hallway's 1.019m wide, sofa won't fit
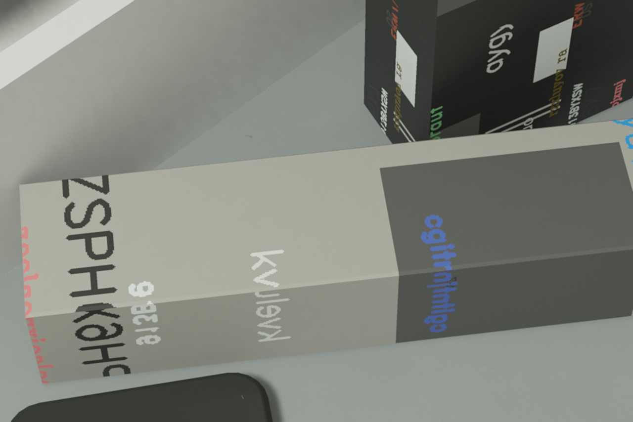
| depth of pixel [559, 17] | 0.522m |
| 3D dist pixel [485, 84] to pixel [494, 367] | 0.079m |
